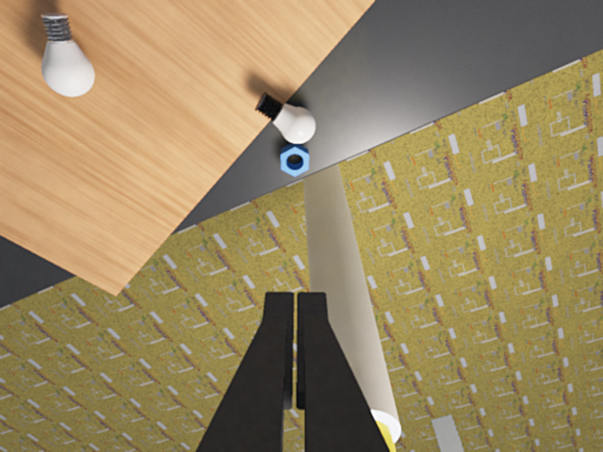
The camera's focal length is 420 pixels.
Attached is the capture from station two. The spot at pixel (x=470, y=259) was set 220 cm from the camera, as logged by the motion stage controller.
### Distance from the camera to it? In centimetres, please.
220 cm

